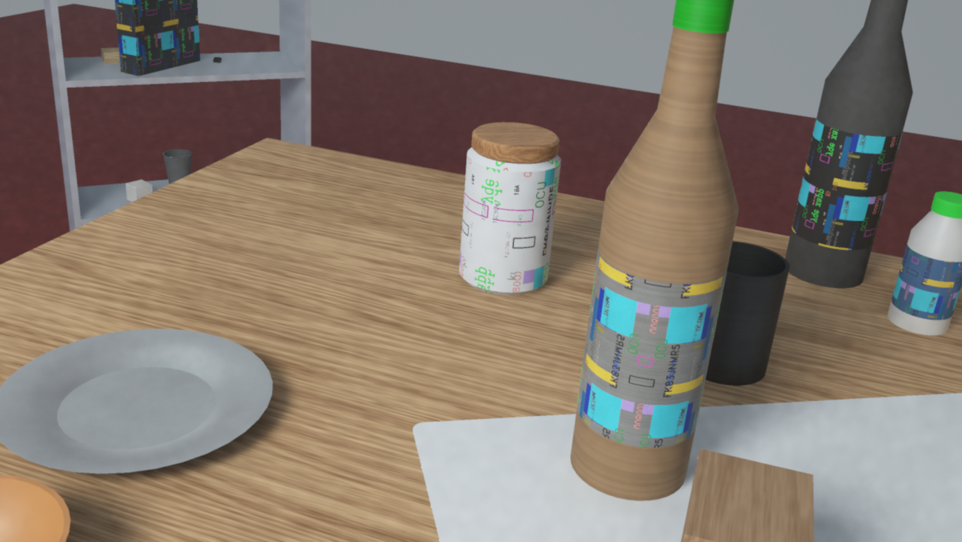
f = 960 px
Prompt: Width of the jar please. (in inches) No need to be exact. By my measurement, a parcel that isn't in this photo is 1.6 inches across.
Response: Approximately 3 inches.

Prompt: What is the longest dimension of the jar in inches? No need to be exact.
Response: About 6 inches, I think.

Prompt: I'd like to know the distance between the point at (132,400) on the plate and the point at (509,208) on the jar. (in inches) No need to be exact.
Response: They're about 13 inches apart.

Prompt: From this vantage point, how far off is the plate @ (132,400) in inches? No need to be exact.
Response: Around 26 inches.

